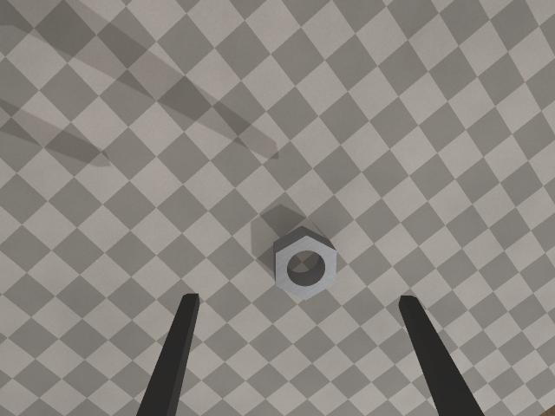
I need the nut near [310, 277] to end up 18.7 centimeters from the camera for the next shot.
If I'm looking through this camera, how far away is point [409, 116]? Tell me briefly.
14.7 centimeters.

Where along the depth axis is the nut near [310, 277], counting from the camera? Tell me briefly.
15.4 centimeters.

